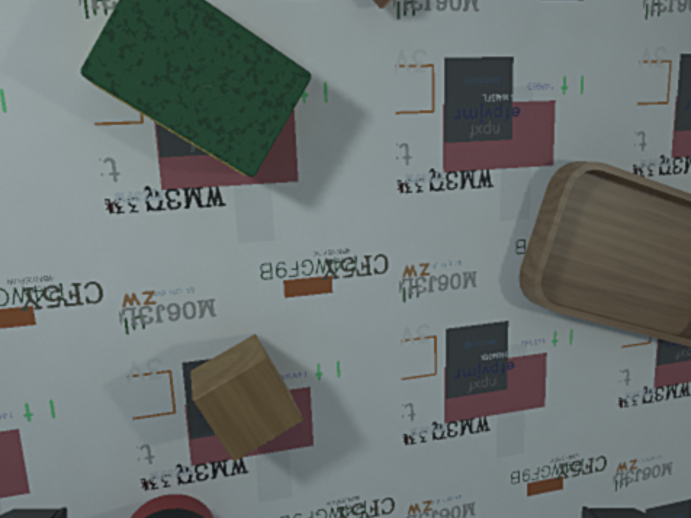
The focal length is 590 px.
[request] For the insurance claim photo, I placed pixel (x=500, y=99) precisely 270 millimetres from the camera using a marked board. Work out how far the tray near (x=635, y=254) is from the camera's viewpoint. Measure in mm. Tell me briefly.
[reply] The camera is 302 millimetres from the tray near (x=635, y=254).
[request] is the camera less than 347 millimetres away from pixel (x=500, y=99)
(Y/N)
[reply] Y
